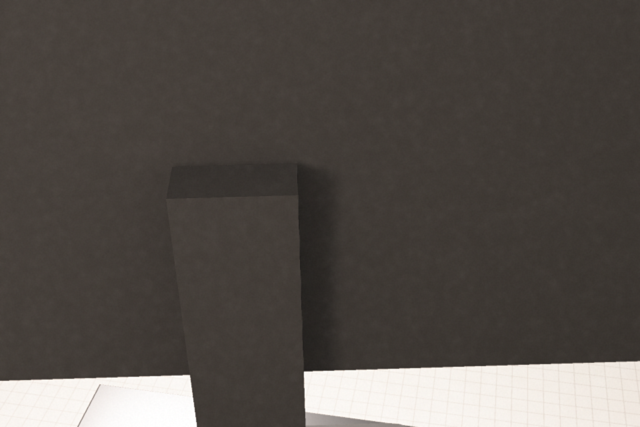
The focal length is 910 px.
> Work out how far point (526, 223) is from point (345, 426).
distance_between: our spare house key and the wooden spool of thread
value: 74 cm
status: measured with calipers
26 cm
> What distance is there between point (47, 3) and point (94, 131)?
5.9 cm
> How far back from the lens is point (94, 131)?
39 cm
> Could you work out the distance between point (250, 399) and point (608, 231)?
19.1 cm
